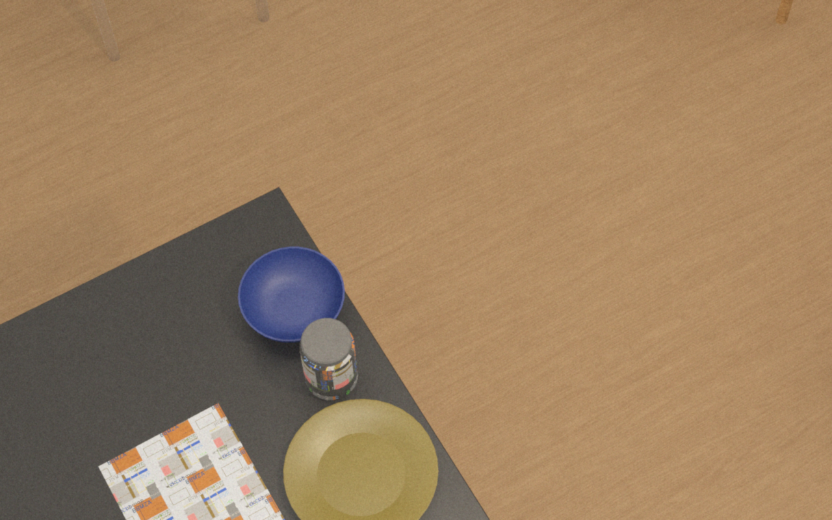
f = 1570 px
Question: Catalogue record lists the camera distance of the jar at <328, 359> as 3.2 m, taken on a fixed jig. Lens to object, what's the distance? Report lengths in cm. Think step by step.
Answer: Depth ≈ 320.0 cm (from the question)
So the depth is 320.0 cm.
